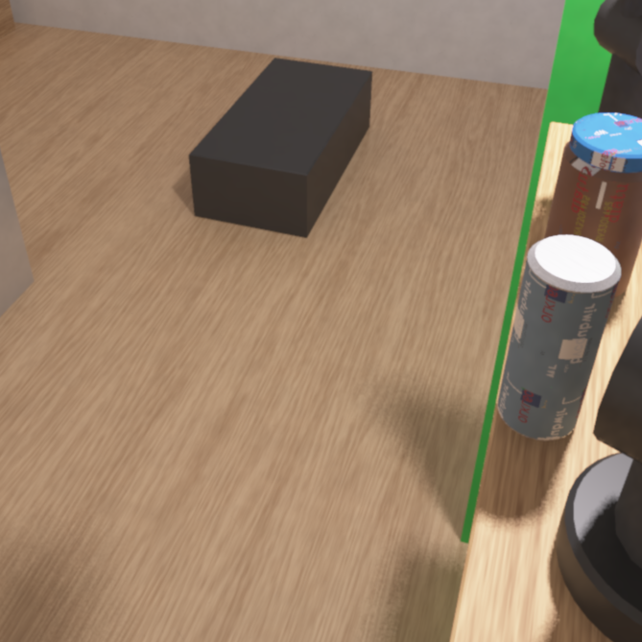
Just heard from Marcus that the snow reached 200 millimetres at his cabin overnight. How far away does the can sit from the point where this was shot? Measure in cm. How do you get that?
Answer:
Real size ≈ 5.1 cm
Edge pixels: (513, 325), (598, 350)
Size in the image = √((598 - 513)² + (350 - 325)²) = 89 px
Focal length ≈ 810 px
Distance from the camera = focal length × real size / size in the image = 810 × 5.1 / 89 = 46.4 cm
